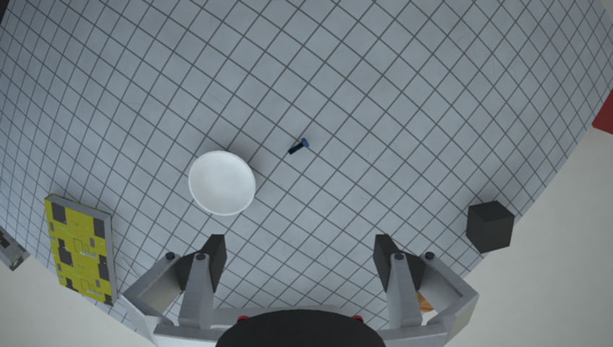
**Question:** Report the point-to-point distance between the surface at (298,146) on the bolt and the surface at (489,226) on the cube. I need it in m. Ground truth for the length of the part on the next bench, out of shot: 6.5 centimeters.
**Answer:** 0.306 m

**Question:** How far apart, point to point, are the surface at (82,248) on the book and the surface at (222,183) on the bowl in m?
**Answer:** 0.305 m

